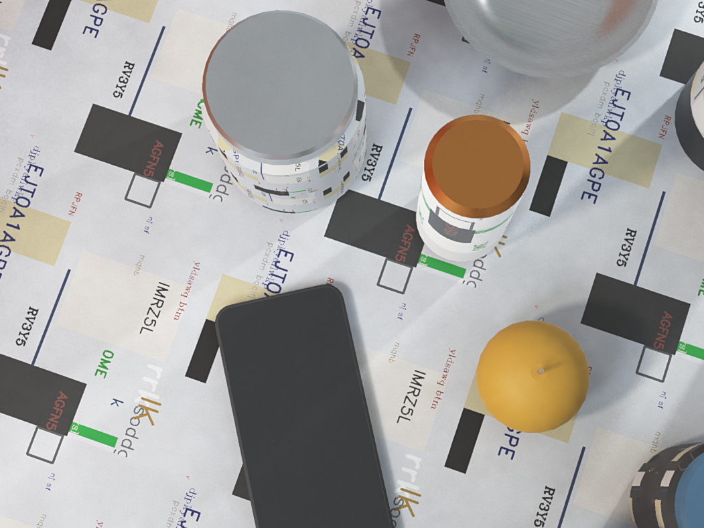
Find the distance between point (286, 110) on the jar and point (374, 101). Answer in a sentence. I get 136 millimeters.
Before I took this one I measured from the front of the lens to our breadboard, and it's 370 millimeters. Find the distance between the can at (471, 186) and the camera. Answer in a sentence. I'd say 623 millimeters.
